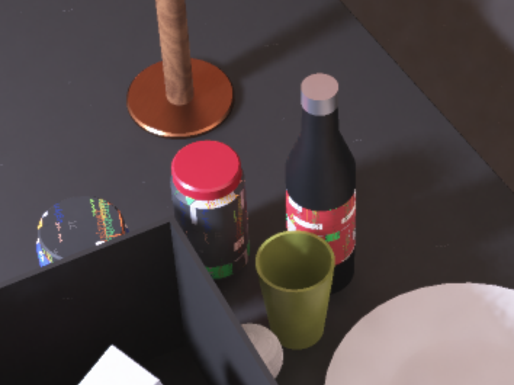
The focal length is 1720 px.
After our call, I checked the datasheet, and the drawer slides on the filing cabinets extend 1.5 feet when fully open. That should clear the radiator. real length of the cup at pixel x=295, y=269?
0.3 feet.
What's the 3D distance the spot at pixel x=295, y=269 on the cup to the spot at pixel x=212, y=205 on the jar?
0.3 feet
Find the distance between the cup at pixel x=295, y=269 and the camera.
Approximately 4.9 feet.
